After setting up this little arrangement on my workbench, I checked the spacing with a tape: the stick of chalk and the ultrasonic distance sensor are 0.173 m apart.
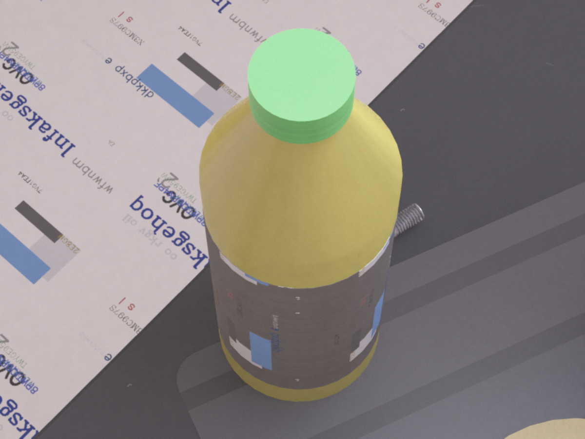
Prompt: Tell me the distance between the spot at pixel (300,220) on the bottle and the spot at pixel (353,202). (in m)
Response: 0.017 m

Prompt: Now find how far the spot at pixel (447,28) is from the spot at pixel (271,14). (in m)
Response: 1.036 m

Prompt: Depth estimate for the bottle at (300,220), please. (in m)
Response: 0.42 m

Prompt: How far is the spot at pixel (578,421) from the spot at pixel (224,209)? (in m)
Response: 0.175 m

